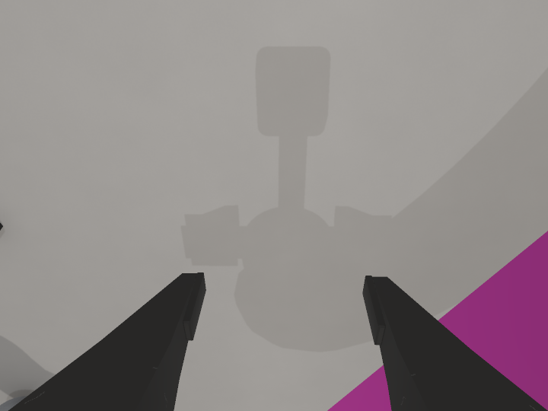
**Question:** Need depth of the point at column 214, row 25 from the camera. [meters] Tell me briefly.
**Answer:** I'd say 0.174 m.

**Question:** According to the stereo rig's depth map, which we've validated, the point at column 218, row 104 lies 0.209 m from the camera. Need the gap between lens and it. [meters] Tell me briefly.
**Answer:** From what you told me, 0.209 m.

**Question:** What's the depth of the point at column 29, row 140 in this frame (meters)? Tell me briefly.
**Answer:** 0.221 m.

